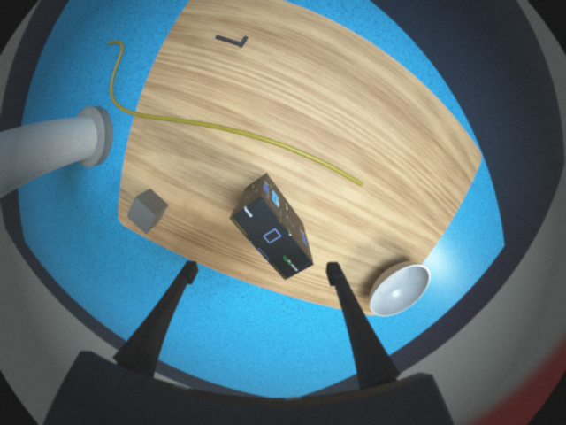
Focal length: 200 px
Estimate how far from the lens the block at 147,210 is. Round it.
0.2 m
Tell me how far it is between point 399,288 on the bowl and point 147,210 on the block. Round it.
0.41 m
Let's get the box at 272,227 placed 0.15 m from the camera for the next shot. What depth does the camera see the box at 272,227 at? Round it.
0.16 m
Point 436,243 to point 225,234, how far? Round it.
0.34 m
